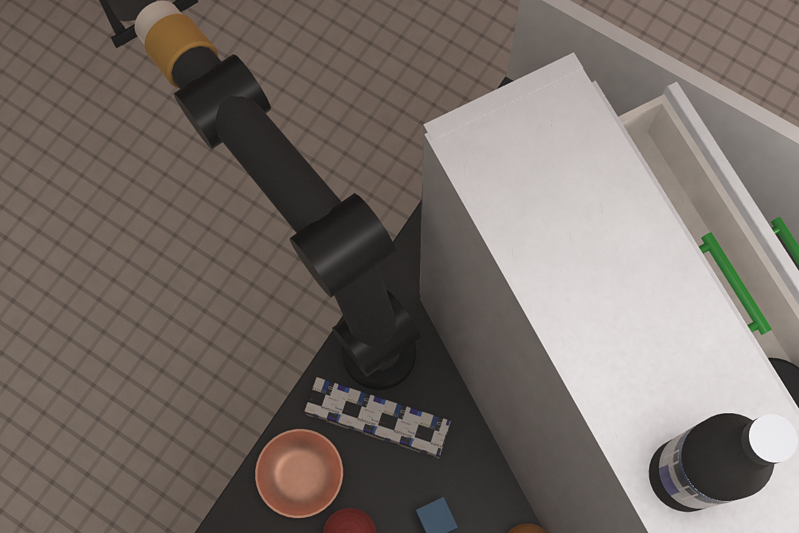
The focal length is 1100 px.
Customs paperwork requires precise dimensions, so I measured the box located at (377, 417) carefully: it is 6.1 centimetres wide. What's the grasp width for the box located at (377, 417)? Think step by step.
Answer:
Actual size ≈ 6.1 cm (from the question)
There's nothing to calculate: the width is 6.1 cm.
